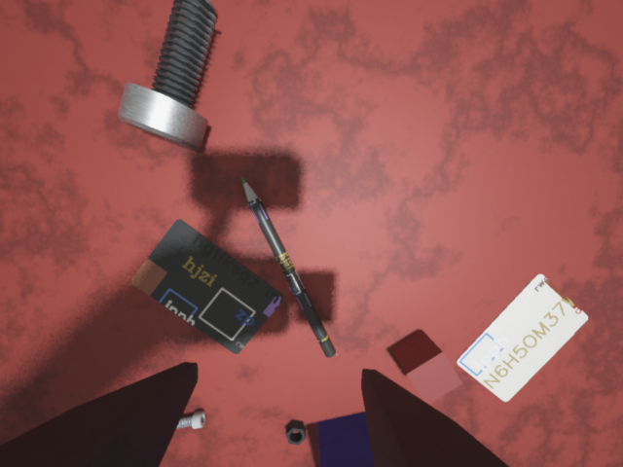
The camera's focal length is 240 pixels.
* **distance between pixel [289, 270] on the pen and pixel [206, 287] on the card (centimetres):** 5.7
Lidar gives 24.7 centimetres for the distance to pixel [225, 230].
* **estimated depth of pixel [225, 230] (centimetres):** 24.7
